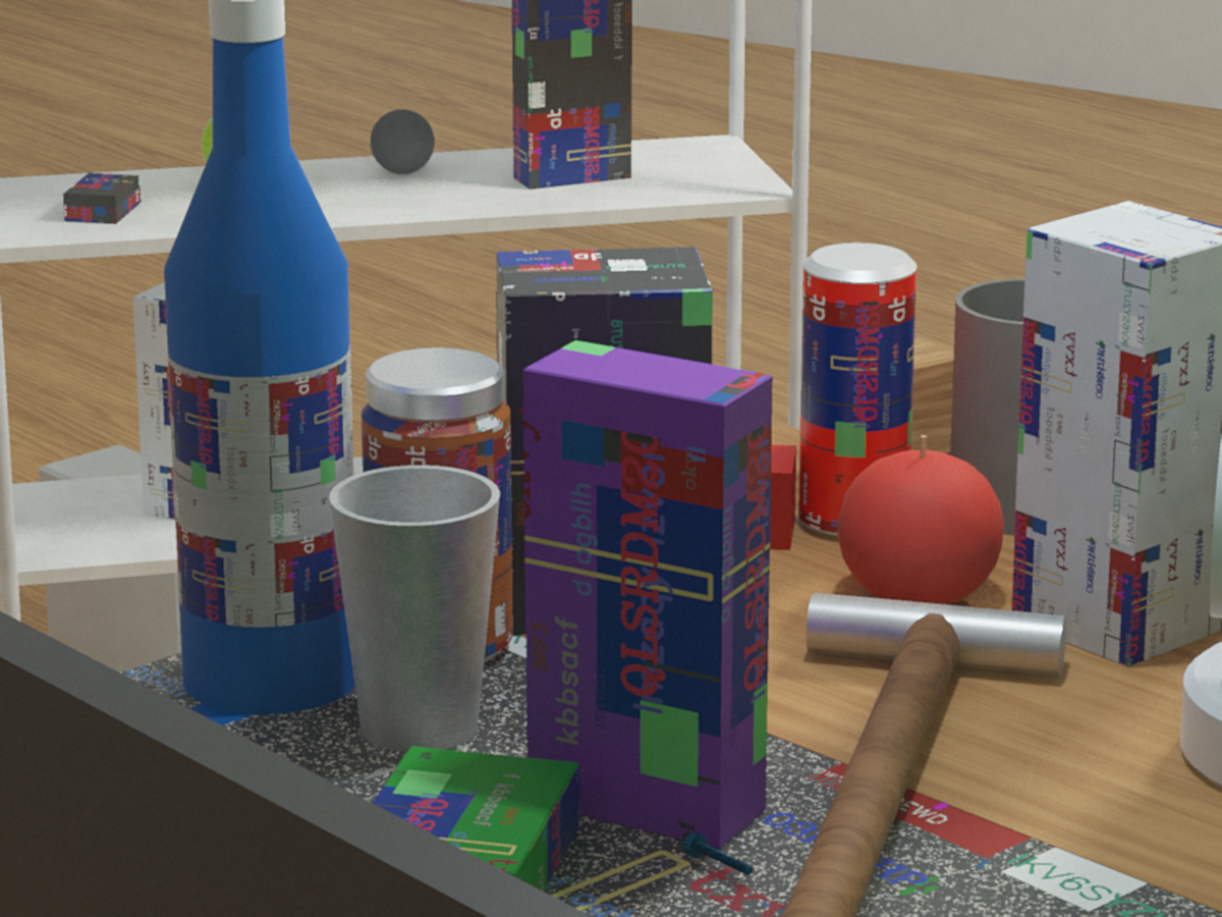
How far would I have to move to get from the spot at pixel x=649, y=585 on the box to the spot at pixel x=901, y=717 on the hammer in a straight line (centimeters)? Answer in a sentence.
In the real scene, the spot at pixel x=649, y=585 on the box and the spot at pixel x=901, y=717 on the hammer are separated by 14 cm, point to point.
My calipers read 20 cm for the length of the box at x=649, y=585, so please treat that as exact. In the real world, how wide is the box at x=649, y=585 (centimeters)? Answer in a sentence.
Width-wise, the box at x=649, y=585 comes in at 10 cm.
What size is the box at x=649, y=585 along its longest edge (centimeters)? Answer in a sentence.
The true length of the box at x=649, y=585, not its pixel size, is 20 cm.
